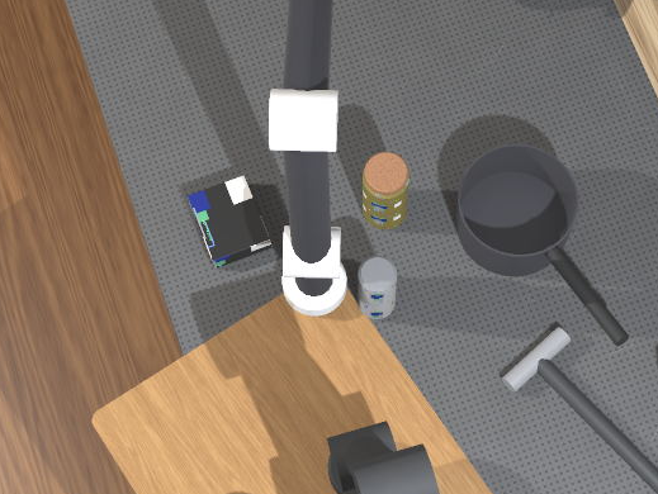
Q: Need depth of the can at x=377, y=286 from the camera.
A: 2.23 m
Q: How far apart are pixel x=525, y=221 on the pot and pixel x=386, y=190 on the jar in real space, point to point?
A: 0.25 m
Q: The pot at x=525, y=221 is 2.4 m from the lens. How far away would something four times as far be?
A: 9.6 m
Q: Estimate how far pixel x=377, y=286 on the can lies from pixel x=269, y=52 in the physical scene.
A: 0.47 m
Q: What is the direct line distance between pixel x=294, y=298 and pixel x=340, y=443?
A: 0.26 m
